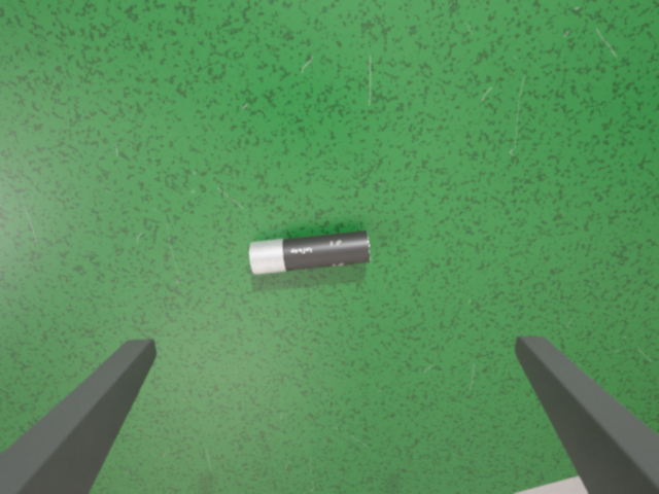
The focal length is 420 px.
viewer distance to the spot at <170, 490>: 33 centimetres
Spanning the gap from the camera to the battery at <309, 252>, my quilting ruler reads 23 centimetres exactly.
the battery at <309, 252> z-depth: 23 centimetres
